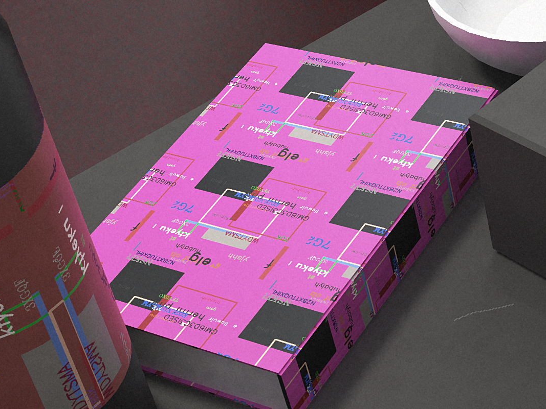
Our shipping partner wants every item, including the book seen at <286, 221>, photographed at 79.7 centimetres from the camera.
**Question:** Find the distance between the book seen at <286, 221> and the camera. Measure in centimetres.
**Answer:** 71.4 centimetres

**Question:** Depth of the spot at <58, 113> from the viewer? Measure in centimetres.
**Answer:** 232.5 centimetres

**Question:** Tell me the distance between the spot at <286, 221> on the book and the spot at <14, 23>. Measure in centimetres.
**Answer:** 187 centimetres

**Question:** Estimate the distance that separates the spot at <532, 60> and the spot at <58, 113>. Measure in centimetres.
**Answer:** 162.5 centimetres

